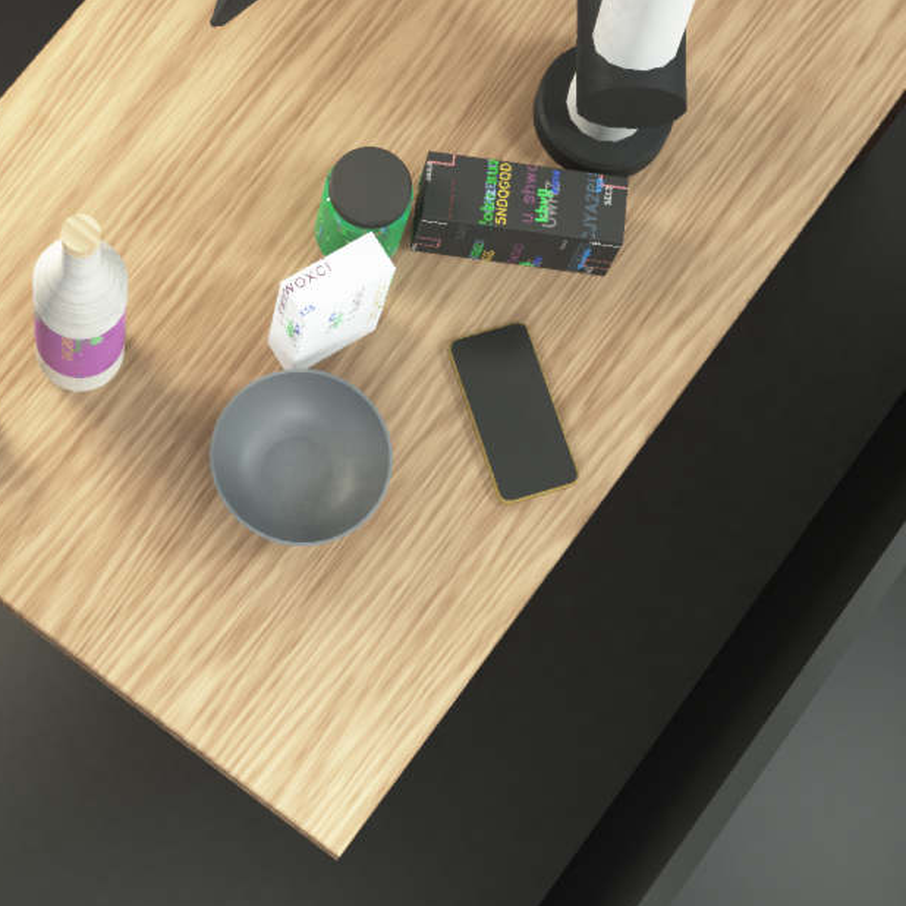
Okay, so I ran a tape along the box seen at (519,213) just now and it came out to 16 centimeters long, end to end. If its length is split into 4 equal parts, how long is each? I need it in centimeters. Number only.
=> 4
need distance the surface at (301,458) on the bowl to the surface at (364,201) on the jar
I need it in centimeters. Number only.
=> 20
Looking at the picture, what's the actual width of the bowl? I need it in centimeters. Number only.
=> 14
